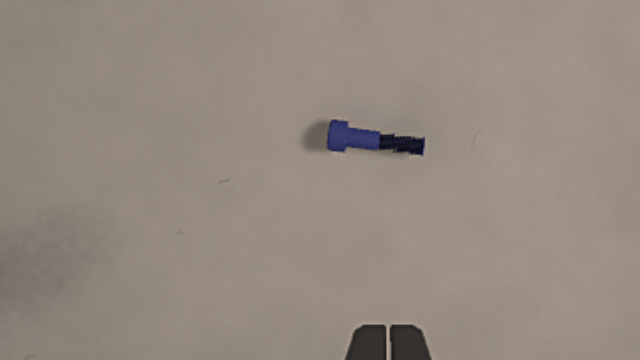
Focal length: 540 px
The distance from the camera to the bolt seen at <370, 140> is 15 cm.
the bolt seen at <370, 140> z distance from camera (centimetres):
15
